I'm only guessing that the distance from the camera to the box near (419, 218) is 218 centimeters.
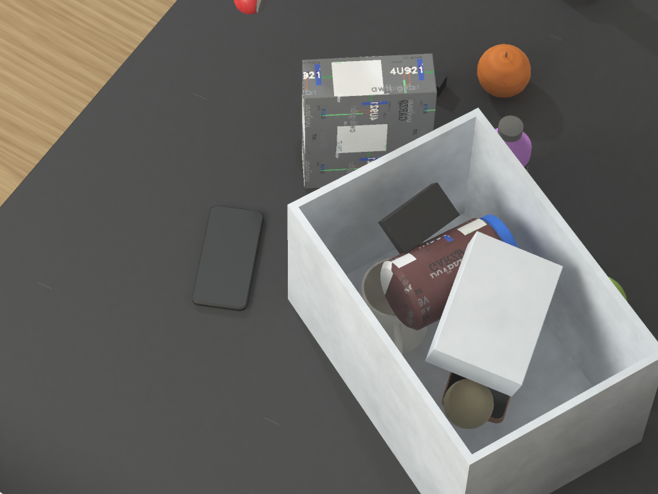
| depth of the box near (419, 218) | 263 centimeters |
